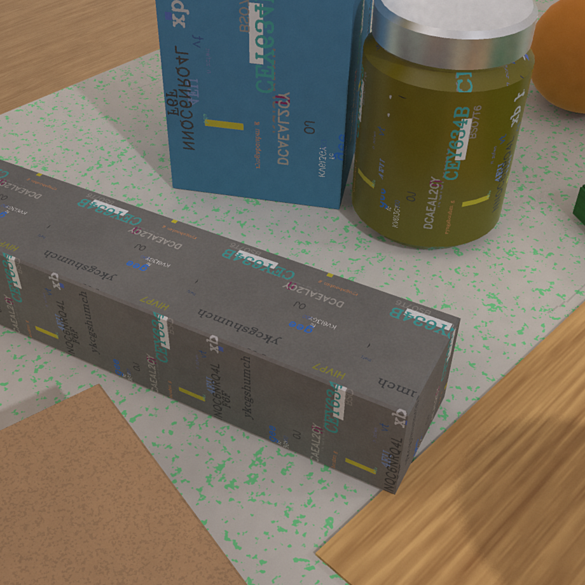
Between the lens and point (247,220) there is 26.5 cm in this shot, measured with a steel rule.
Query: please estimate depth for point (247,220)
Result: 26.5 cm
